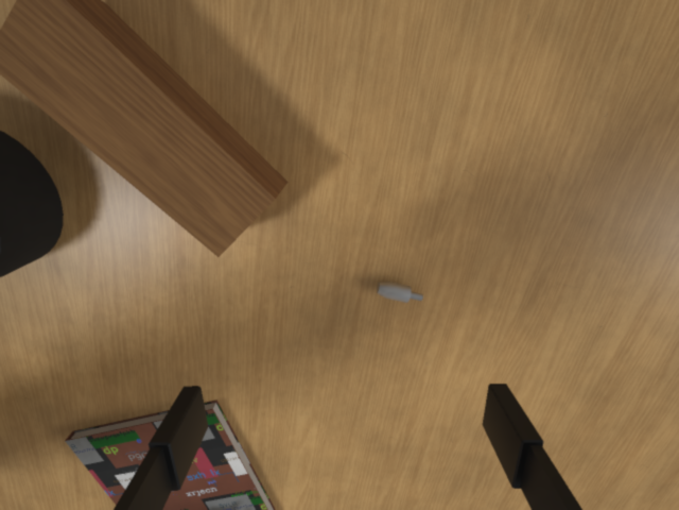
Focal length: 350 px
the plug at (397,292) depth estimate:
9.8 inches
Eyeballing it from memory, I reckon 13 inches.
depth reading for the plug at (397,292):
9.8 inches
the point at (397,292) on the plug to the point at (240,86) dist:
6.6 inches
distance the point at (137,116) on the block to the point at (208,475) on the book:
12.3 inches
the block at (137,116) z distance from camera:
6.7 inches
